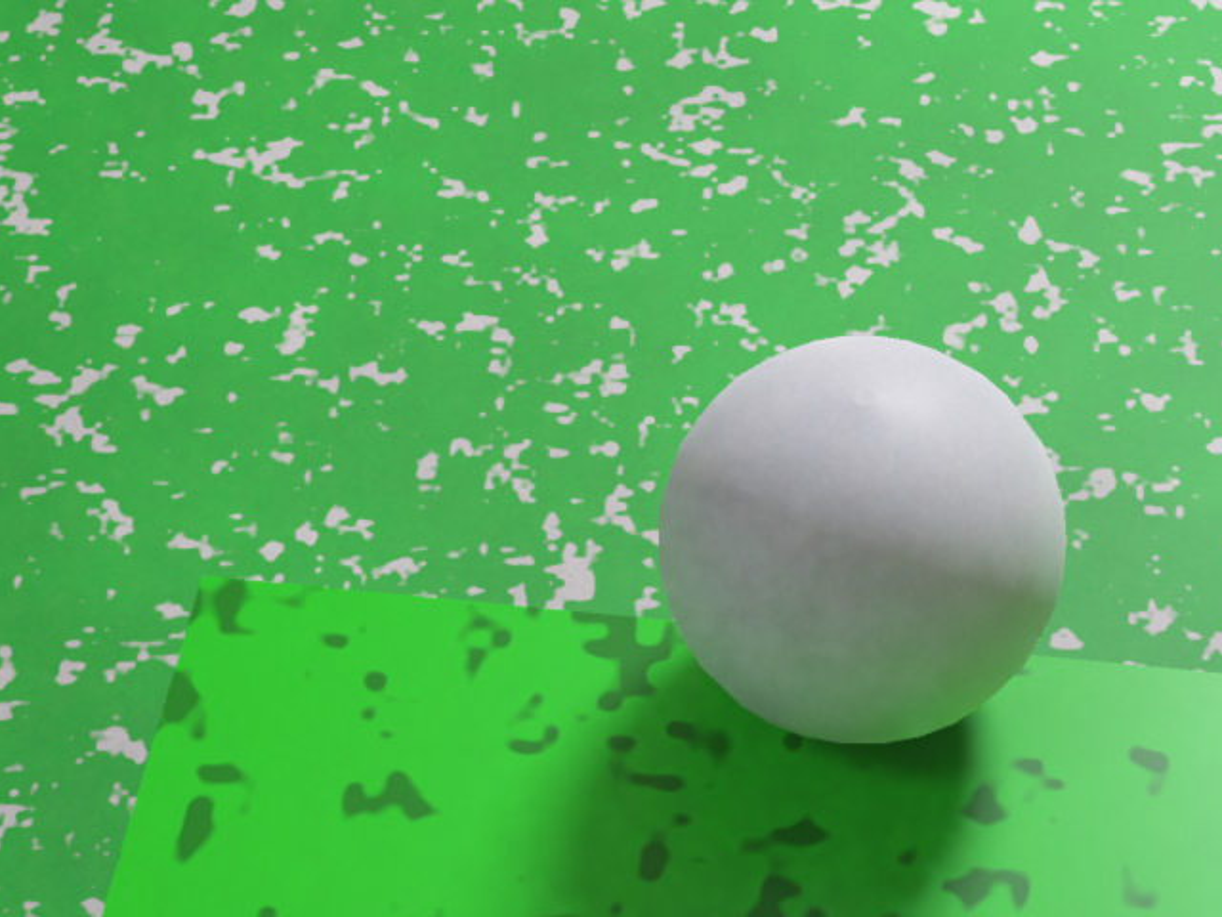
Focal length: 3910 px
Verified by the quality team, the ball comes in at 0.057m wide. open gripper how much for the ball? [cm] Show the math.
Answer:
Actual size = 5.7 cm, as given
Answer: 5.7 cm
